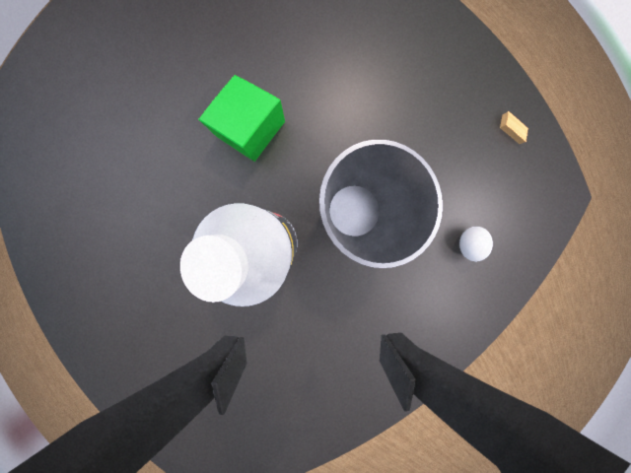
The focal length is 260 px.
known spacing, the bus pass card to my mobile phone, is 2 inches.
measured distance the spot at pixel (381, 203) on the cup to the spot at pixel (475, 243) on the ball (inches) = 4
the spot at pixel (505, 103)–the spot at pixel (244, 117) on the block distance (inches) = 14
